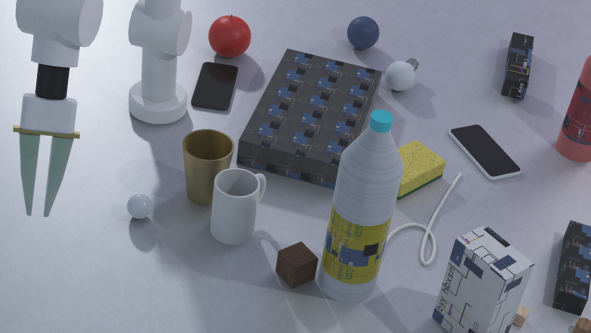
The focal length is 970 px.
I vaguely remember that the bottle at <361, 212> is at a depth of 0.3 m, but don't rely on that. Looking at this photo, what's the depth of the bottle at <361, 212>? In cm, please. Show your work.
Actual size ≈ 8.6 cm
Edges: (332, 198), (393, 213)
Size in the image = √((393 - 332)² + (213 - 198)²) = 63 px
Distance from the camera = focal length × actual size / size in the image = 970 × 8.6 / 63 = 132.4 cm
